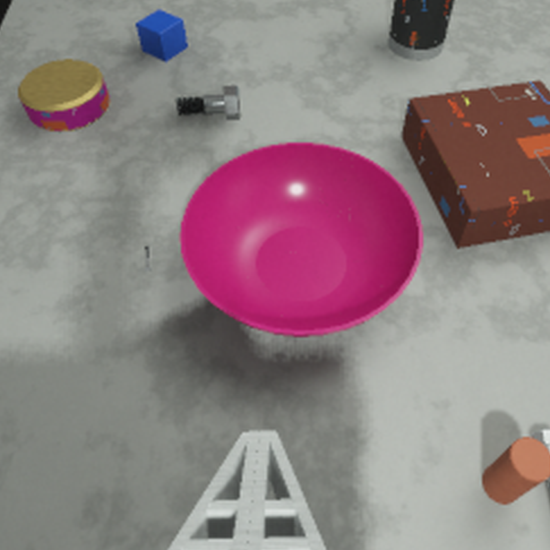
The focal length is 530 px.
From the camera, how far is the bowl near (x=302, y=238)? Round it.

0.47 meters

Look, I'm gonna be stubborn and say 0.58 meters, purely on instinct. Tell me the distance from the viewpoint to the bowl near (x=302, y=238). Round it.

0.47 meters

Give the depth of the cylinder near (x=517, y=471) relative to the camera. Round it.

0.3 meters

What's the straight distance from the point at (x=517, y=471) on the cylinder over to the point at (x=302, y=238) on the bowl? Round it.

0.24 meters

